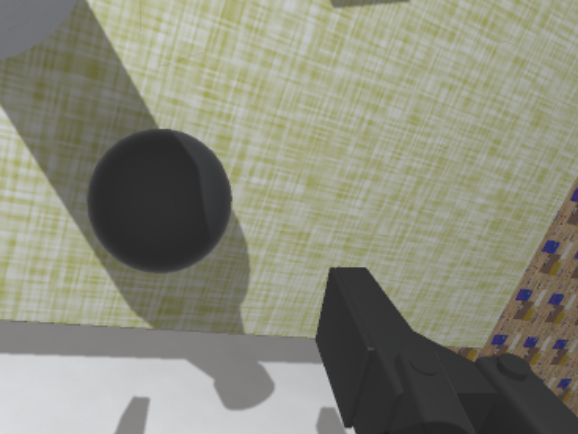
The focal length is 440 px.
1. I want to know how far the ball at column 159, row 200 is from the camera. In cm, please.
16.5
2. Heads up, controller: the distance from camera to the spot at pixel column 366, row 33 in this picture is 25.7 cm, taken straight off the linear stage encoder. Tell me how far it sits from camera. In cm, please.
25.7
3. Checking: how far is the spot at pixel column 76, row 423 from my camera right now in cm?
26
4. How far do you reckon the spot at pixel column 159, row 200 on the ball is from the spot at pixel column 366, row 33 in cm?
16.1
